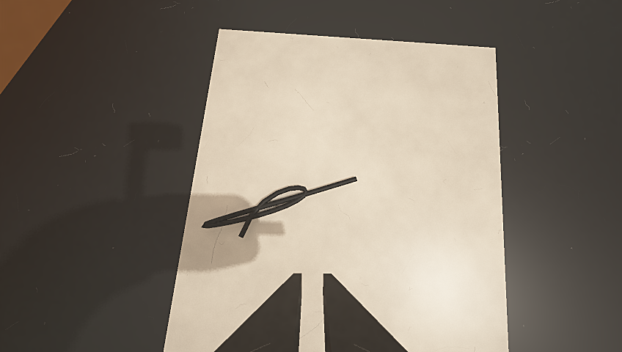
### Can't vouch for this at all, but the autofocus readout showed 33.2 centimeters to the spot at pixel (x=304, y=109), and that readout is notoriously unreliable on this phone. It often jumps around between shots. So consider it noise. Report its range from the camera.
approx. 26.5 centimeters

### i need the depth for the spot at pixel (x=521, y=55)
approx. 27.4 centimeters

